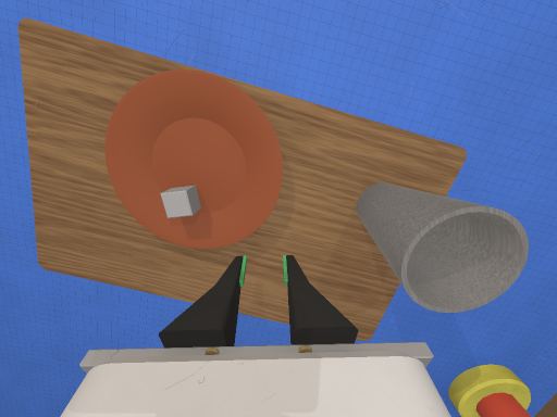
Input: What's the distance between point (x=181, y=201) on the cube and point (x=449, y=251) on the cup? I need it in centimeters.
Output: 21.8
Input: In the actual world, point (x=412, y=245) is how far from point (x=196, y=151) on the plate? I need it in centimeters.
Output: 18.9
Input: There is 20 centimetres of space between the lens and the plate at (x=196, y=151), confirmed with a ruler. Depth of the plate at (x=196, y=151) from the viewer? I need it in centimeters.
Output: 20
